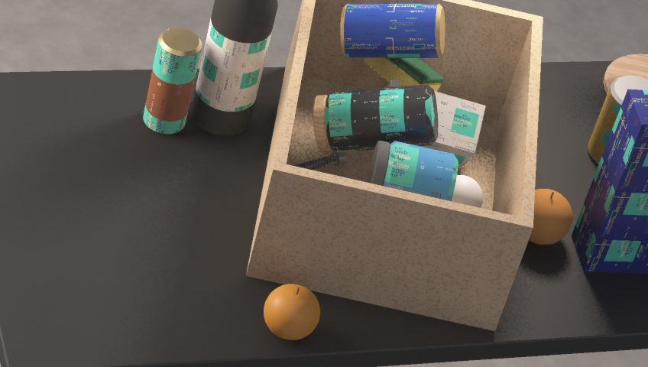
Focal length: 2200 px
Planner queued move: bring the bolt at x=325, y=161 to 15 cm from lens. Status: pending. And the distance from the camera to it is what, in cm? 272 cm
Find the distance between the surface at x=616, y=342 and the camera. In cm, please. 263 cm
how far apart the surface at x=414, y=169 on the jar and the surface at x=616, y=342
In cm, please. 33 cm
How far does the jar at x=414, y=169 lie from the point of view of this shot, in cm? 256 cm
